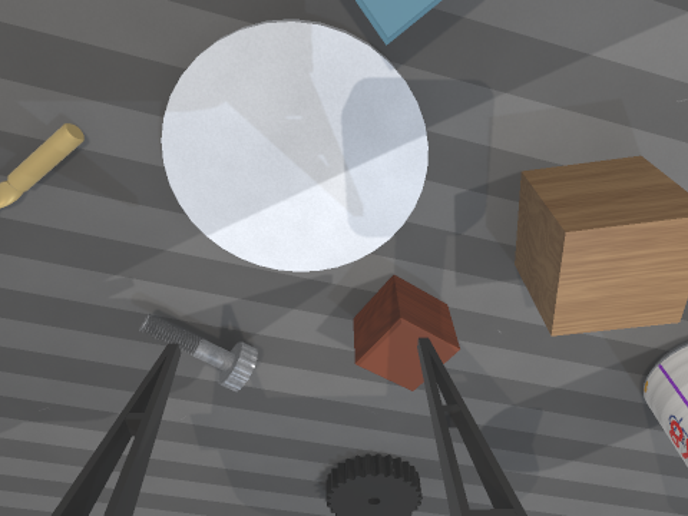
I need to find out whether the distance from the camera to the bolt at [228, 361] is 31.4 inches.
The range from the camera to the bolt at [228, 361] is 7.9 inches.
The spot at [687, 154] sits 6.5 inches from the camera.
